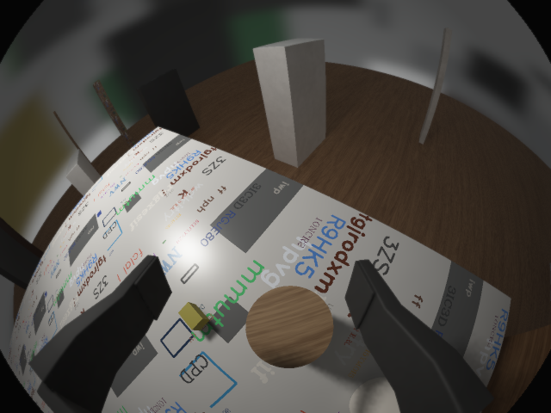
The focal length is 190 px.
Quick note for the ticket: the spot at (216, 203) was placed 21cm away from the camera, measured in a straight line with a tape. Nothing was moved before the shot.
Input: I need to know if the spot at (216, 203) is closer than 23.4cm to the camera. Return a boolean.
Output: True
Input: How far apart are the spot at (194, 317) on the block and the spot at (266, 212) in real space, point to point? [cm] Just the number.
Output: 12
